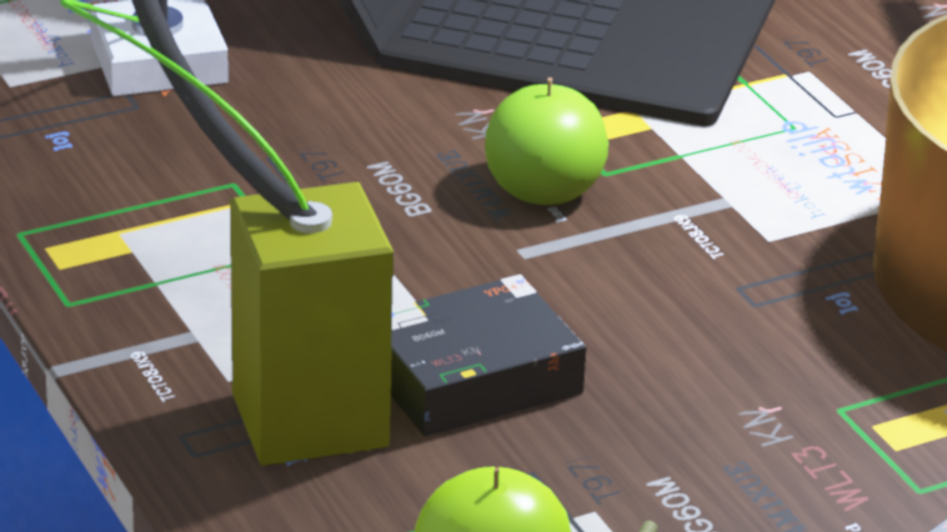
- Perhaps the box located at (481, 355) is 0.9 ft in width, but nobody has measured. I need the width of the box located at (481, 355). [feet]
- Around 0.3 ft across.
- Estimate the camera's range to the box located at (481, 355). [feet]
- Looks like 5.1 ft.
